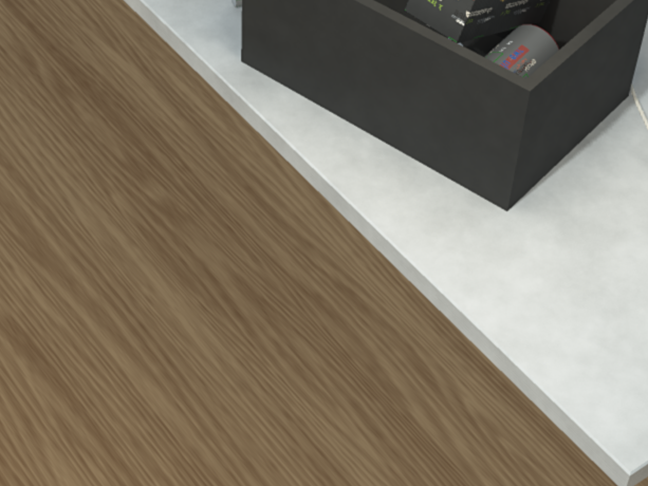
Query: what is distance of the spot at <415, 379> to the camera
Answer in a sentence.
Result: That's 8 feet.
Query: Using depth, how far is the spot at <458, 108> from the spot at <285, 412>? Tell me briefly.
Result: About 3 feet, straight-line.
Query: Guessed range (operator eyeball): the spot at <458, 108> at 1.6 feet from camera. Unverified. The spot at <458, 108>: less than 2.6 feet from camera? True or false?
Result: false
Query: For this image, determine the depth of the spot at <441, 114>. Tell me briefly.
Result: Around 5.2 feet.
